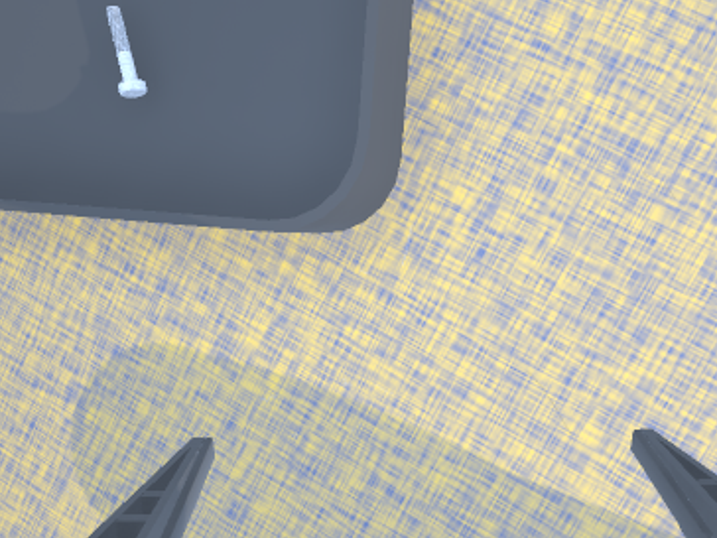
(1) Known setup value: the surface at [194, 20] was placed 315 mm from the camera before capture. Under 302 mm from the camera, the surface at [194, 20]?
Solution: No
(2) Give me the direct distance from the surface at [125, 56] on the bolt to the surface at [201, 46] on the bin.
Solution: Straight line: 37 mm.
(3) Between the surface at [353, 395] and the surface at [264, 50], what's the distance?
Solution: It comes to 169 mm.
